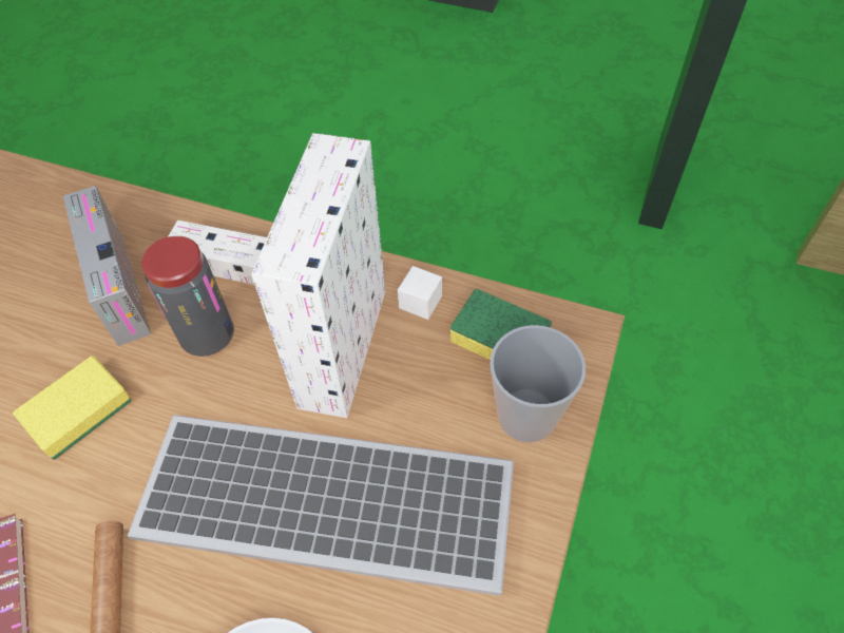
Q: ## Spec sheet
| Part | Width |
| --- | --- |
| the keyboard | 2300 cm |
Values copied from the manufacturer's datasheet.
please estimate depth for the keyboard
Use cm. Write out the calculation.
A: 2300 cm can't be right, so I'll go by the picture.
True span ≈ 12.9 cm
Edge pixels: (314, 567), (332, 437)
Span in the image = √((332 - 314)² + (567 - 437)²) = 131 px
Focal length ≈ 750 px
Distance from the camera = focal length × true span / span in the image = 750 × 12.9 / 131 = 73.9 cm
